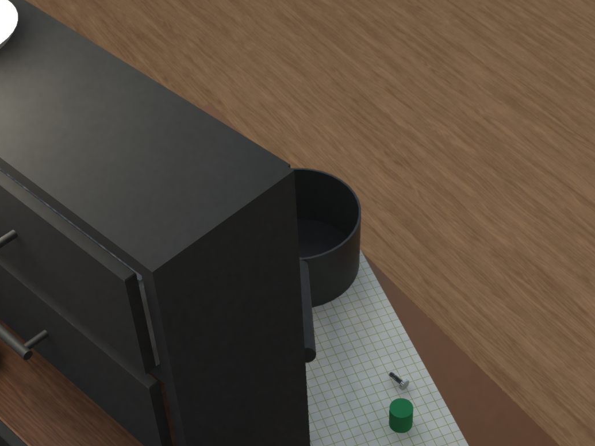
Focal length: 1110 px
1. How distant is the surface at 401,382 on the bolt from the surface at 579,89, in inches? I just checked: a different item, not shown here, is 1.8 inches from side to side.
70.6
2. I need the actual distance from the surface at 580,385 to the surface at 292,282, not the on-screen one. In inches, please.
53.3
